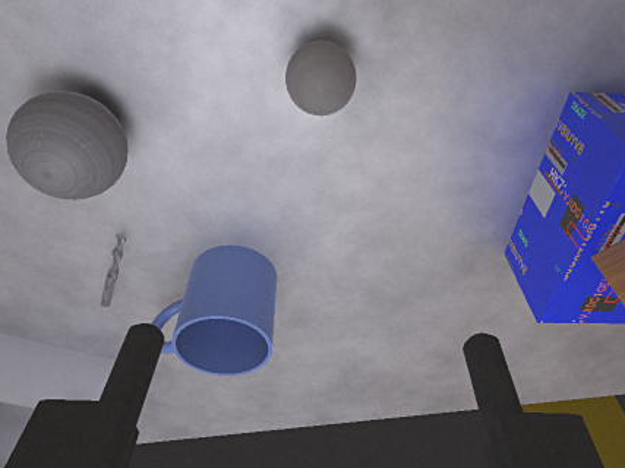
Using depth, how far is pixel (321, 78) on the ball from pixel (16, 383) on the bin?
16.1 inches
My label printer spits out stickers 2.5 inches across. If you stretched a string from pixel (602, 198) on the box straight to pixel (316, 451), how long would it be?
90.4 inches
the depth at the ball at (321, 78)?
10.1 inches
